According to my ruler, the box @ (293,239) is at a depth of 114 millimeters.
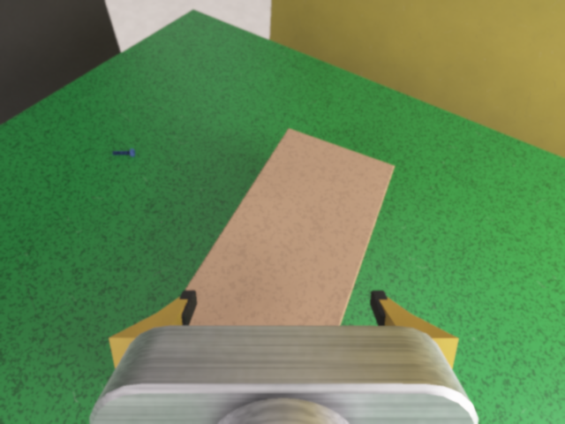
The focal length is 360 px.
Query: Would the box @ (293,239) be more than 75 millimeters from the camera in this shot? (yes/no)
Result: Yes
